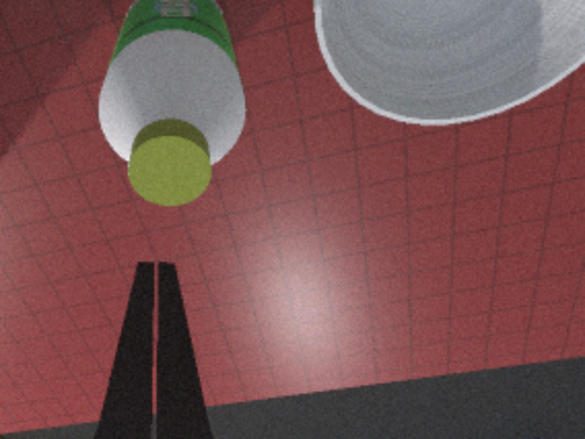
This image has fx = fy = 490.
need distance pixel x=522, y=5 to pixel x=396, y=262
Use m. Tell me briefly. The distance from pixel x=522, y=5 to pixel x=396, y=262 is 0.208 metres.
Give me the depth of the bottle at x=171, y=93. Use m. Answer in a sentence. In camera coordinates, the bottle at x=171, y=93 has a depth of 0.178 metres.
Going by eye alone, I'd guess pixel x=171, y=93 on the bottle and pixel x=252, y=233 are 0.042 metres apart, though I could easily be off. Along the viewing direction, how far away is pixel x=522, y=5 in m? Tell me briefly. The scene depth at pixel x=522, y=5 is 0.309 metres.
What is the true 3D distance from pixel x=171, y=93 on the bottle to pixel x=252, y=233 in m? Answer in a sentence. A straight line from pixel x=171, y=93 on the bottle to pixel x=252, y=233 would be 0.227 metres long.
